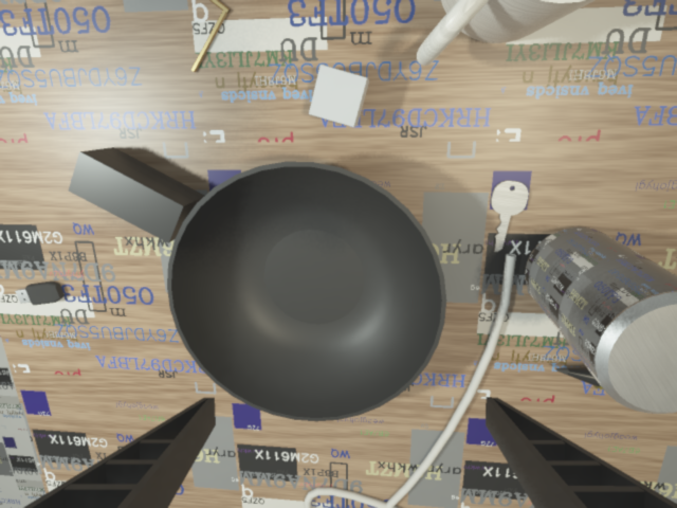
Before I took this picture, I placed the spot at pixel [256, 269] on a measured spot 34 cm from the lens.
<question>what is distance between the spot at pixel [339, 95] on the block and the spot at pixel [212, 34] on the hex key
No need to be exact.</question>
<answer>Straight line: 10 cm.</answer>
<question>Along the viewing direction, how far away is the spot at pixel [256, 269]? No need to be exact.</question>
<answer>34 cm from the camera.</answer>
